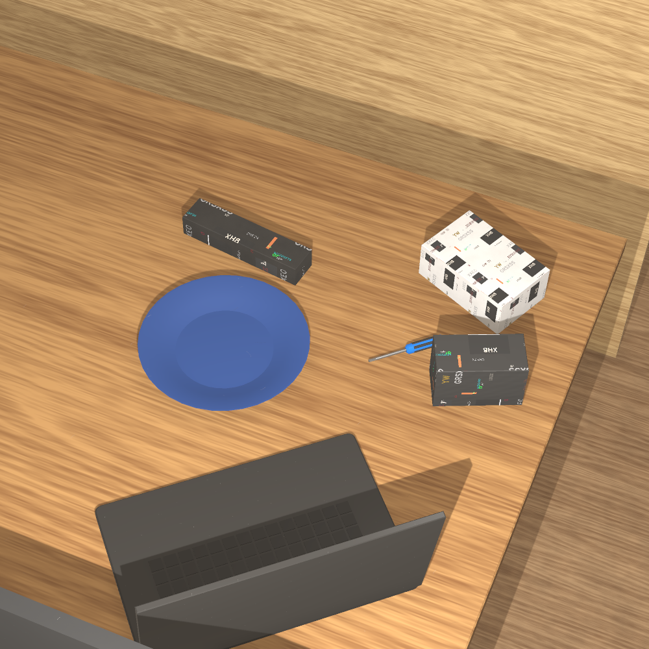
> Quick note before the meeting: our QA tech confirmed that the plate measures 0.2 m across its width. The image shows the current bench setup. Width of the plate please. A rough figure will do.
0.2 m.
